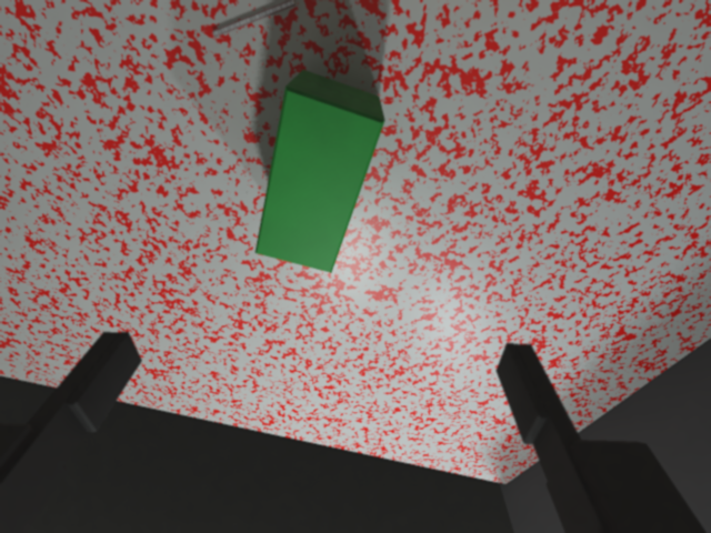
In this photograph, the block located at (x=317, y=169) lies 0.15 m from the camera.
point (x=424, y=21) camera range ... 0.16 m
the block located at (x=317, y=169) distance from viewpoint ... 0.15 m
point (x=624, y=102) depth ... 0.18 m
